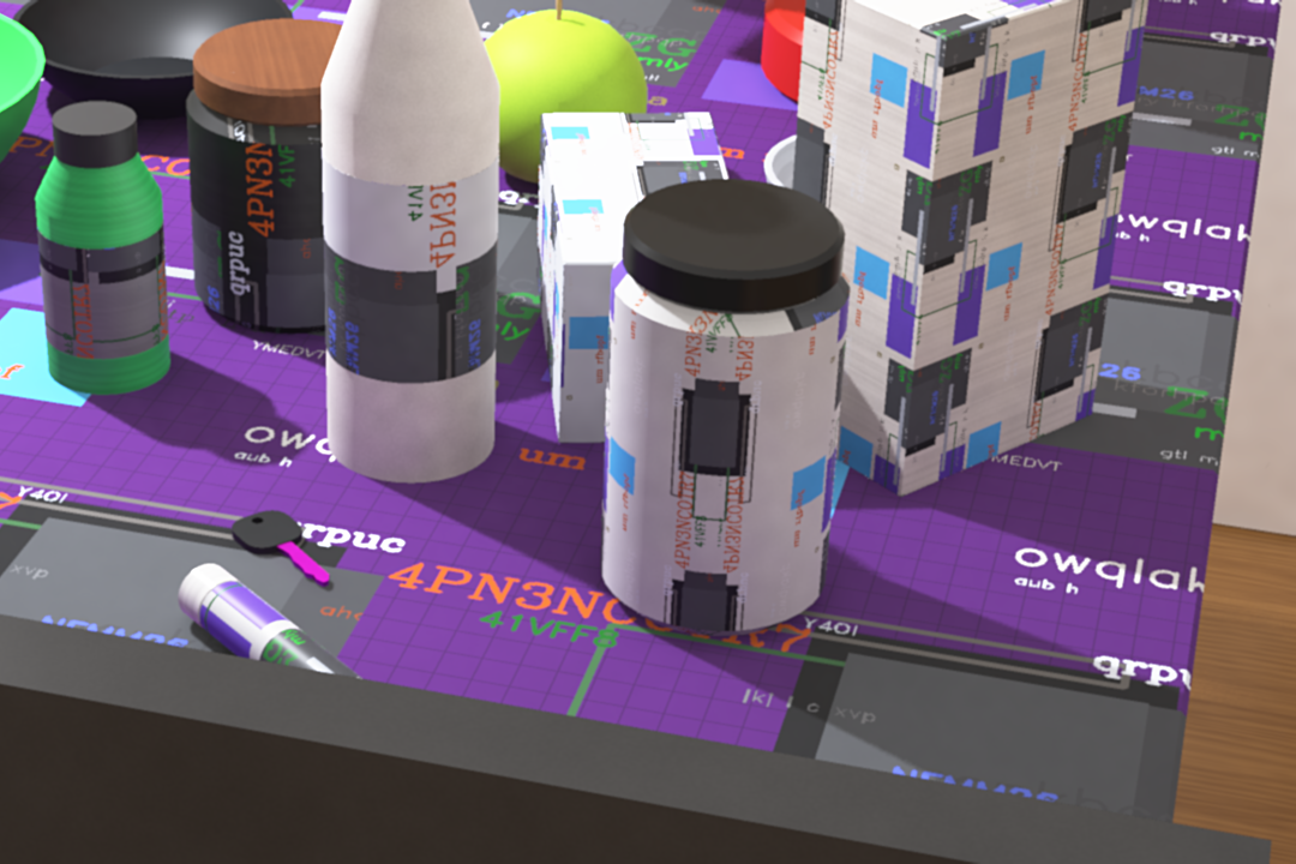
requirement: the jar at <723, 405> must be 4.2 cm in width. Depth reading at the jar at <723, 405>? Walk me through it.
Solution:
Real span ≈ 7.3 cm
Opposite edges: (607, 402), (839, 412)
Apparent span = sqrt((839 - 607)^2 + (412 - 402)^2) = 232 px
Focal length ≈ 2860 px
Depth = focal length * real span / apparent span = 2860 * 7.3 / 232 = 90.0 cm
